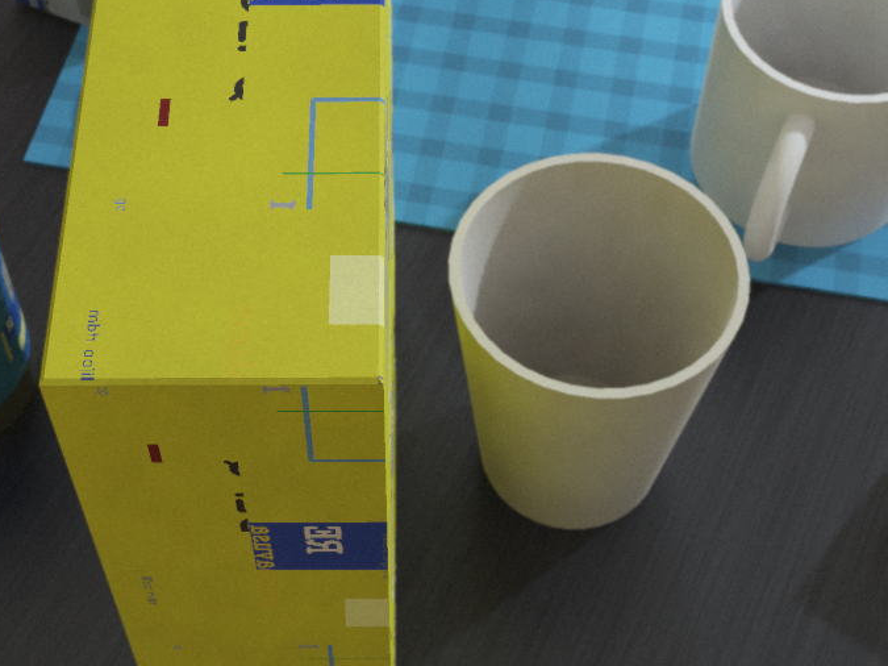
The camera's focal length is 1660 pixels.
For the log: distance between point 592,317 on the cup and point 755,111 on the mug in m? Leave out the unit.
0.091
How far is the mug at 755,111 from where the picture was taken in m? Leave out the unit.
0.564
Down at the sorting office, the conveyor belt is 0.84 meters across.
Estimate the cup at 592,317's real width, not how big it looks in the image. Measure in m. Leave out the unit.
0.081
